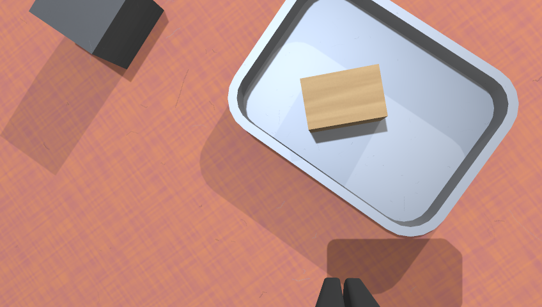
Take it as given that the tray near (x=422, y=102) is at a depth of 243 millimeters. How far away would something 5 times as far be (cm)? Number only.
121.5
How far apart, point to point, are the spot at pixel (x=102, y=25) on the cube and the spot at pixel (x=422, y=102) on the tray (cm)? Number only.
16.8
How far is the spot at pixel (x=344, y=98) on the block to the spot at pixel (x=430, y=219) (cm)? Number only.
7.2
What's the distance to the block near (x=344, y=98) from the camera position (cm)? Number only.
21.9
